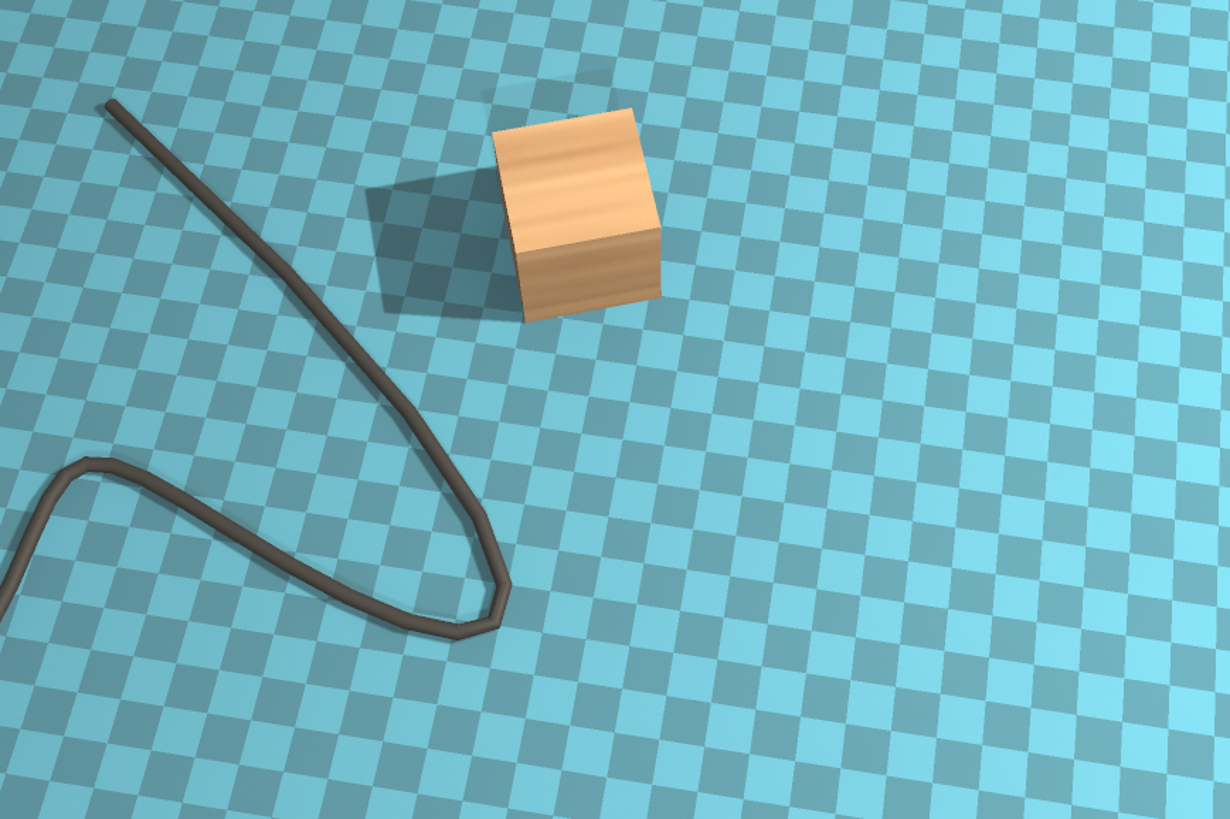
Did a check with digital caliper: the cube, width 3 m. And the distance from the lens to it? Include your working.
3 m can't be right, so I'll go by the picture.
True span ≈ 2.9 cm
Opposite edges: (508, 227), (654, 200)
Span in the image = √((654 - 508)² + (227 - 200)²) = 148 px
Focal length ≈ 1940 px
Distance = focal length × true span / span in the image = 1940 × 2.9 / 148 = 38.0 cm
